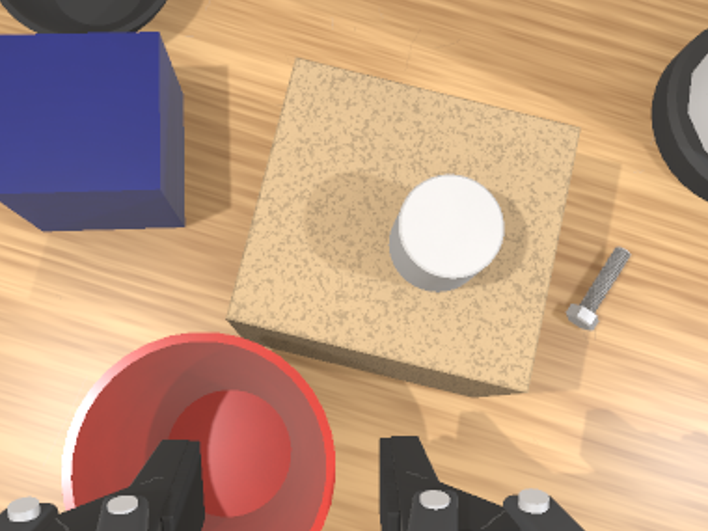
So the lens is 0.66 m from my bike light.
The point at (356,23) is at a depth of 0.387 m.
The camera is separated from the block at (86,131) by 0.304 m.
